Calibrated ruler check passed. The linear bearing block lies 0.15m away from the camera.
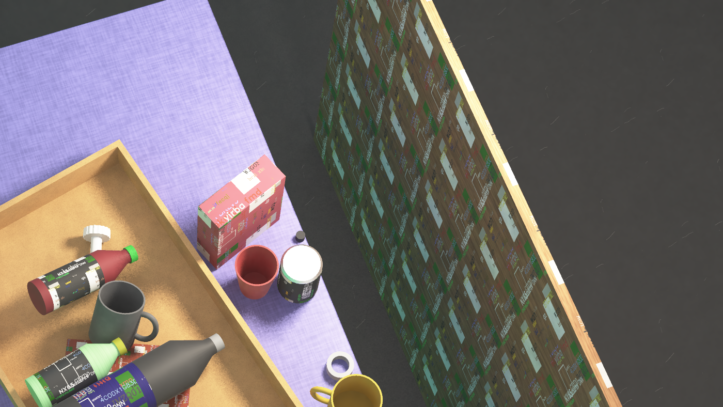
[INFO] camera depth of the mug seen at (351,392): 2.81m
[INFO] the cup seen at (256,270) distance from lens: 2.88m
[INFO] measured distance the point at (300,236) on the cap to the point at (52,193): 0.45m
